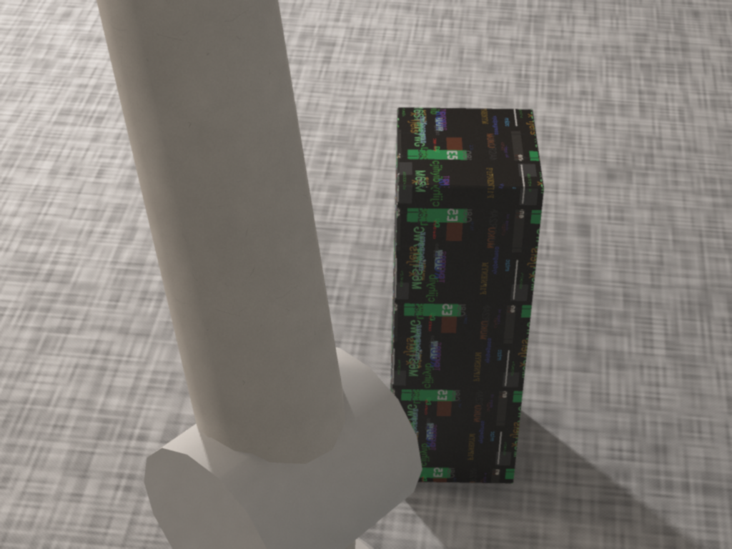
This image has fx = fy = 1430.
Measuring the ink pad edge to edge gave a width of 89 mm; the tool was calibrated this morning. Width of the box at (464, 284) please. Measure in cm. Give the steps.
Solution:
Distance from the camera ≈ 74.4 cm
Edges: (392, 293), (532, 296)
Apparent size = √((532 - 392)² + (296 - 293)²) = 140 px
Actual size = distance from the camera × apparent size / focal length = 74.4 × 140 / 1430 = 7.3 cm
